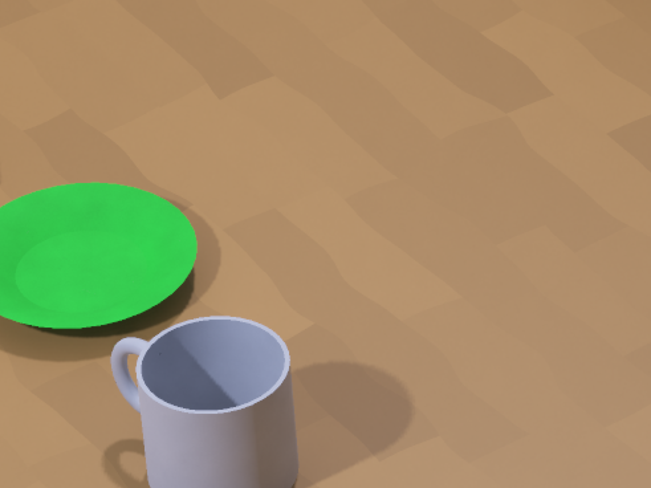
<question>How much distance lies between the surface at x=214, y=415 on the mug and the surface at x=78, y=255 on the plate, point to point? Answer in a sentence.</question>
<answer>The 3D distance between the surface at x=214, y=415 on the mug and the surface at x=78, y=255 on the plate comes to 0.28 m.</answer>
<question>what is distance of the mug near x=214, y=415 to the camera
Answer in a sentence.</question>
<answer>The range from the camera to the mug near x=214, y=415 is 2.85 m.</answer>
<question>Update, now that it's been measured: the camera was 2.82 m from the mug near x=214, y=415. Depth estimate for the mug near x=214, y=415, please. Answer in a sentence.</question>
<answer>The mug near x=214, y=415 sits 2.82 m from the camera.</answer>
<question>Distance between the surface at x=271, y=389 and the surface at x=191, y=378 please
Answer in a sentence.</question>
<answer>The segment joining the surface at x=271, y=389 and the surface at x=191, y=378 has a length of 0.09 m.</answer>
